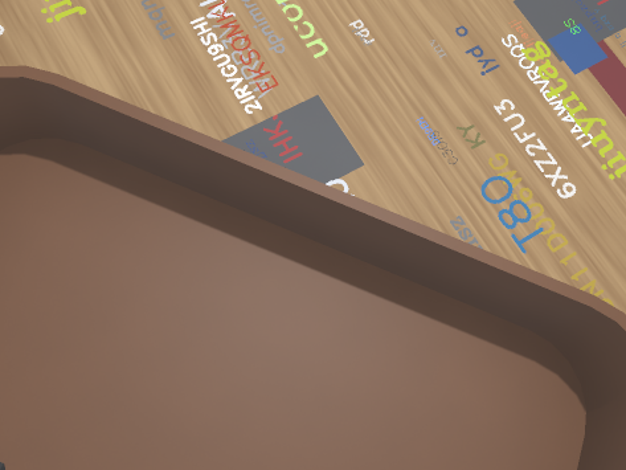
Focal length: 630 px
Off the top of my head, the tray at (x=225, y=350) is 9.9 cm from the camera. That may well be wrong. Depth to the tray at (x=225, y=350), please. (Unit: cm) 23.9 cm.
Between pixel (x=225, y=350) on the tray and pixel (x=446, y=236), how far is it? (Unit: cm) Estimated: 9.3 cm.
